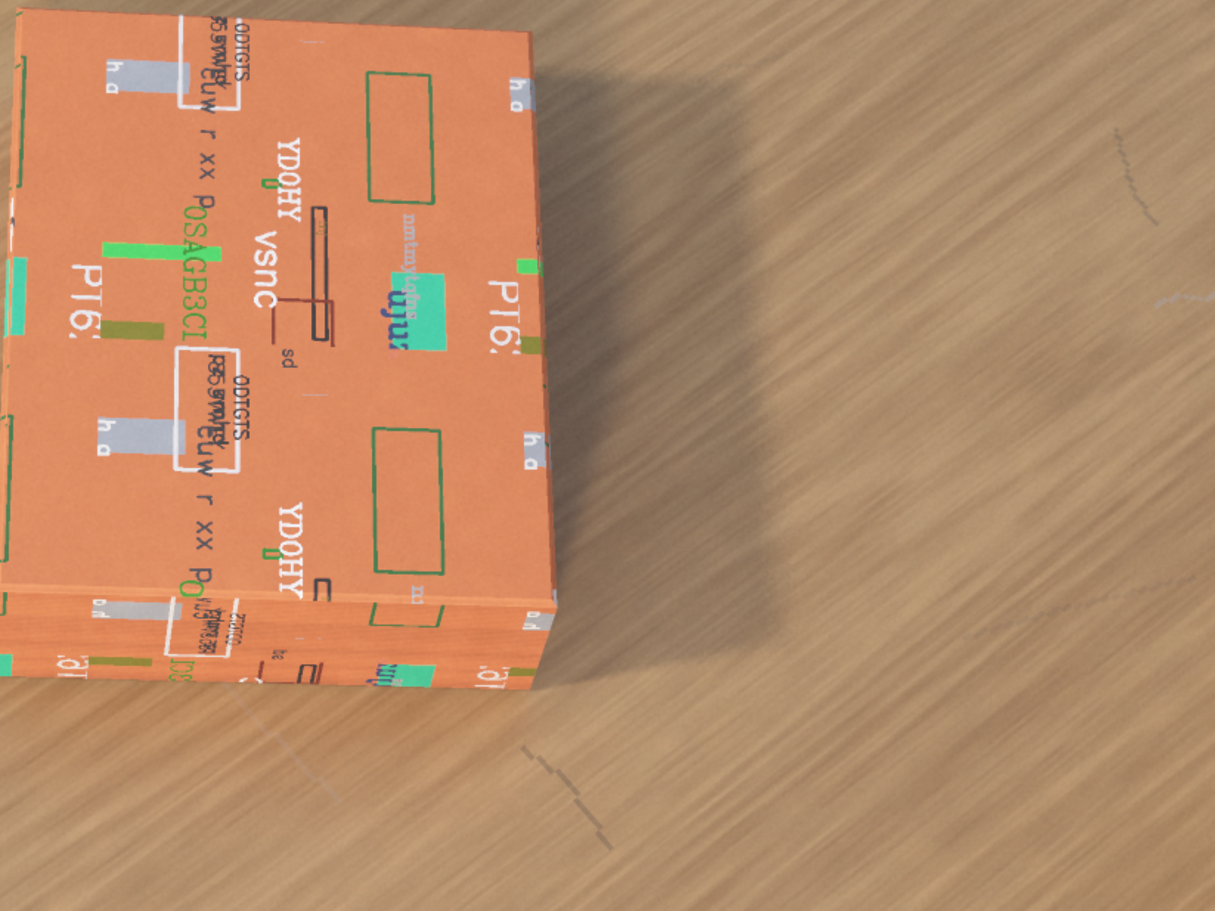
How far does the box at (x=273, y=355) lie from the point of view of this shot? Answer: 47.8 cm.
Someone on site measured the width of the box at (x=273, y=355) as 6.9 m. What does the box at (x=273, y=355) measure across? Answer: About 6.9 cm, going by the photo. Is 6.9 m a typo?
